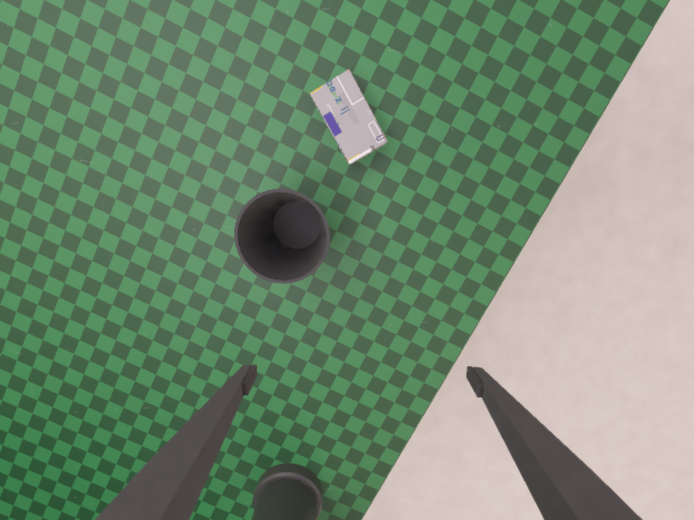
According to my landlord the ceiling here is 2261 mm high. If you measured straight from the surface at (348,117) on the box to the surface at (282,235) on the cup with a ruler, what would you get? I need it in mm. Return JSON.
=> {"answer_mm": 151}
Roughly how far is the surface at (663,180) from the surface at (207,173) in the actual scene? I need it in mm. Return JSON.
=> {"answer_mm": 1317}
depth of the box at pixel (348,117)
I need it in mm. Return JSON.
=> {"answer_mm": 414}
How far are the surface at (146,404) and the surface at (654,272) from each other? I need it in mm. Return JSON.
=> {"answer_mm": 1410}
